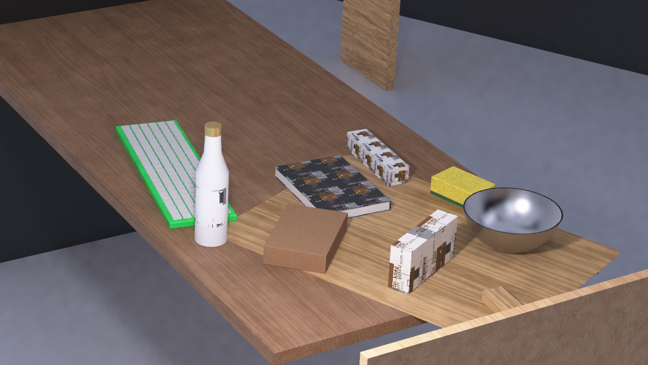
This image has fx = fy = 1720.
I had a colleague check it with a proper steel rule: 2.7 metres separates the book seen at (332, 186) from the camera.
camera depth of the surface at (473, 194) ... 2.6 metres
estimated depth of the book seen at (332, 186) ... 2.7 metres
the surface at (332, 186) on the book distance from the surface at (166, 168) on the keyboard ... 0.3 metres
